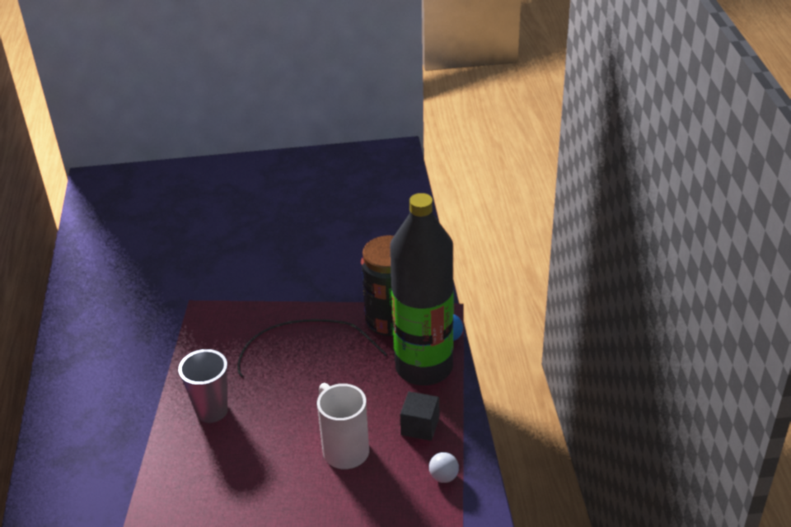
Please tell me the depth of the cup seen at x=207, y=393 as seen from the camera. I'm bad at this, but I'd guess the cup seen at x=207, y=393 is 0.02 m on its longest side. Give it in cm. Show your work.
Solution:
Actual size ≈ 10.3 cm
Edge pixels: (201, 350), (205, 421)
Size in pixels = √((205 − 201)² + (421 − 350)²) = 71 px
Focal length ≈ 1090 px
Distance = focal length × actual size / size in pixels = 1090 × 10.3 / 71 = 158.1 cm
